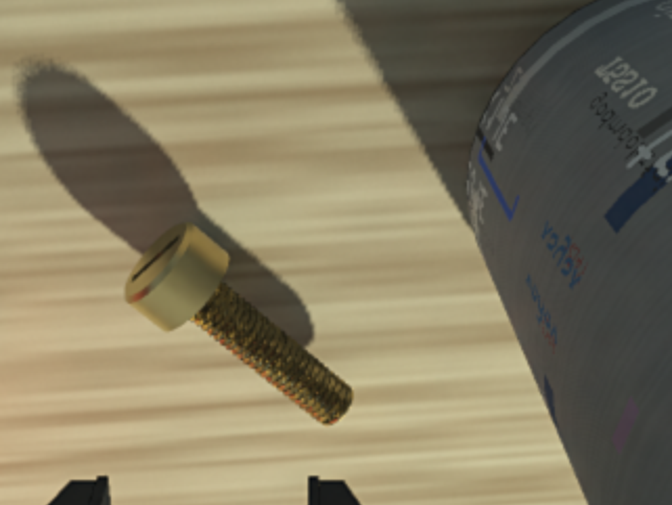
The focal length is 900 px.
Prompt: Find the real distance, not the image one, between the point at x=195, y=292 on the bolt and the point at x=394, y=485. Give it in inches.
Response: 3 in

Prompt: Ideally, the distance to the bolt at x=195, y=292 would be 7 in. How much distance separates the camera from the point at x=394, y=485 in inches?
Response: 8 in

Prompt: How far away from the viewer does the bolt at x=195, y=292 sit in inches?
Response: 6 in

